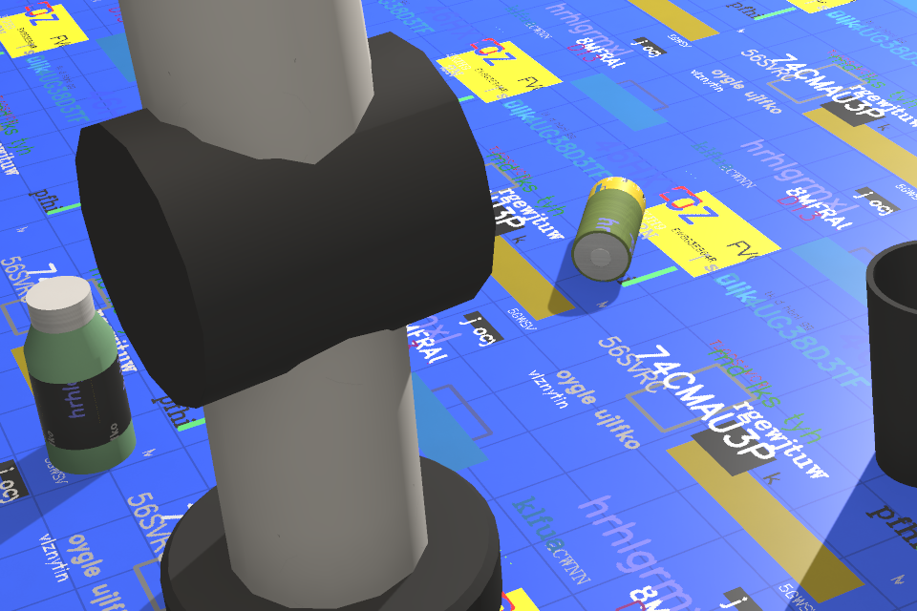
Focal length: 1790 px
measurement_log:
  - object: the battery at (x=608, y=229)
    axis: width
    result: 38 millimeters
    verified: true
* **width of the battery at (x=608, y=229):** 38 millimeters
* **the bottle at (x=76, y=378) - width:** 50 millimeters
